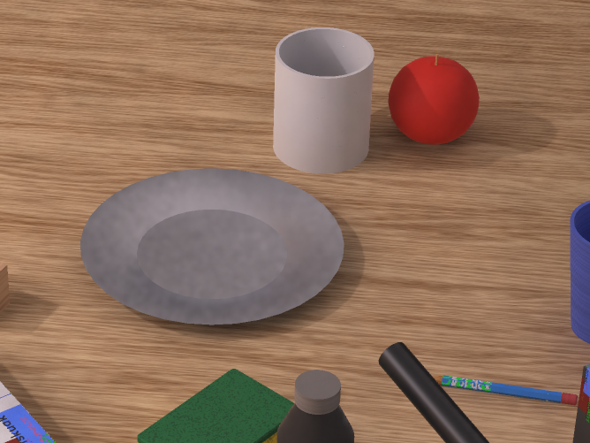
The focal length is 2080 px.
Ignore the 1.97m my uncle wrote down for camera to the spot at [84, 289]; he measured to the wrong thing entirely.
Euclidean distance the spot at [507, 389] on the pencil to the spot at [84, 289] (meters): 0.35
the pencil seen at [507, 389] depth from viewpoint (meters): 1.57
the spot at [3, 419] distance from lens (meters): 1.46
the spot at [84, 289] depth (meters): 1.66
